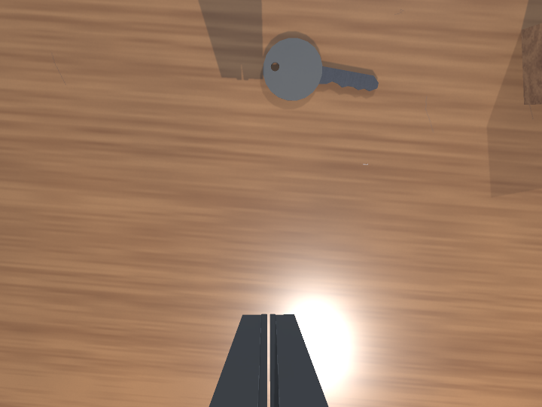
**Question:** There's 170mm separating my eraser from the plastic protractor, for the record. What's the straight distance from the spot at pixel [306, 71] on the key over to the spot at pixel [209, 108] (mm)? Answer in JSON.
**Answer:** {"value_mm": 49}

